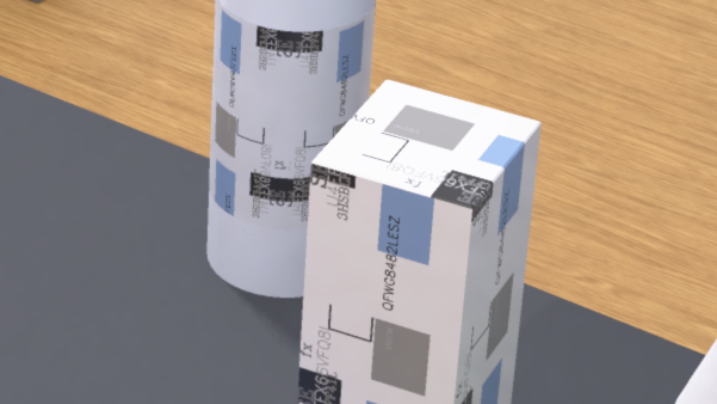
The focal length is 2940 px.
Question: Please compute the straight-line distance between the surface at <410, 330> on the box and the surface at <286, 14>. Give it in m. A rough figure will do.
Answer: About 0.22 meters.

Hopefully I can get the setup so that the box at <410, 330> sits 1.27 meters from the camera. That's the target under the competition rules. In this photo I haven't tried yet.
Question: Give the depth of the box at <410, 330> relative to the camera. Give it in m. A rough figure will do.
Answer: About 1.2 meters.

